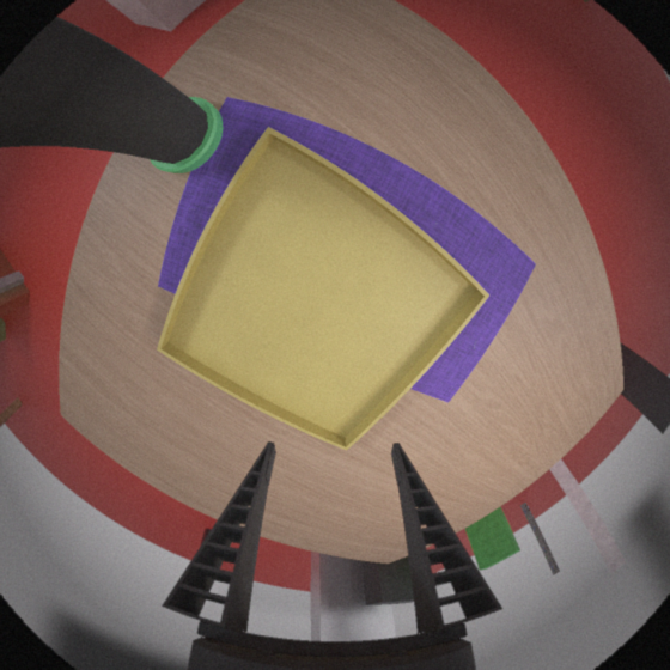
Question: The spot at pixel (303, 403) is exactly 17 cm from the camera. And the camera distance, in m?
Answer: 0.17

